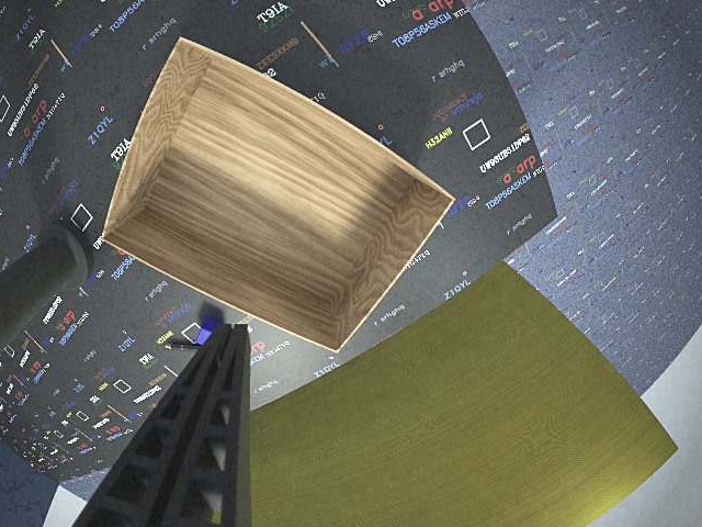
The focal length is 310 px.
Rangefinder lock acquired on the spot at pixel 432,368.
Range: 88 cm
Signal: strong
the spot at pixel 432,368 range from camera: 88 cm
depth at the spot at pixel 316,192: 40.7 cm
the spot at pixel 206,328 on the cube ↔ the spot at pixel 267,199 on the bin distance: 22.4 cm
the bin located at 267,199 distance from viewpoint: 39.9 cm
